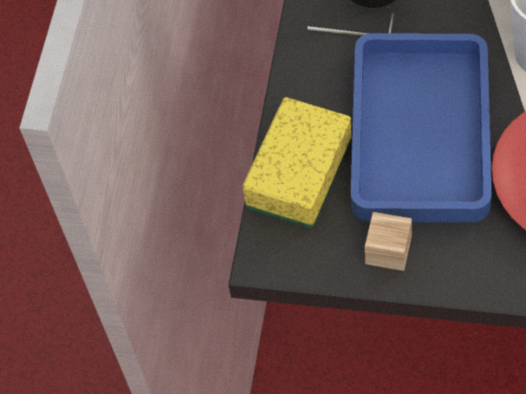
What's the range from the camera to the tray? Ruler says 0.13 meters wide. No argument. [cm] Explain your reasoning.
Physical size ≈ 13.0 cm, as given
Opposite edges: (352, 127), (488, 128)
Size in pixels = √((488 − 352)² + (128 − 127)²) = 136 px
Focal length ≈ 1470 px
Depth = focal length × physical size ÷ size in pixels = 1470 × 13.0 ÷ 136 = 140.5 cm
